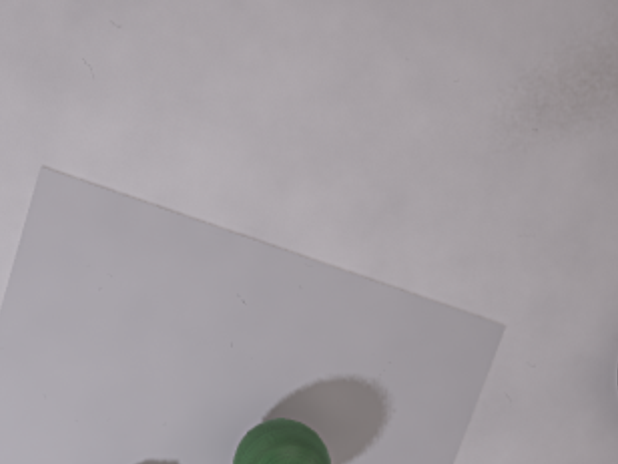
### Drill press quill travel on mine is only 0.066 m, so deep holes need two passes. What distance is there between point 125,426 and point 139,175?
Roughly 0.146 m.

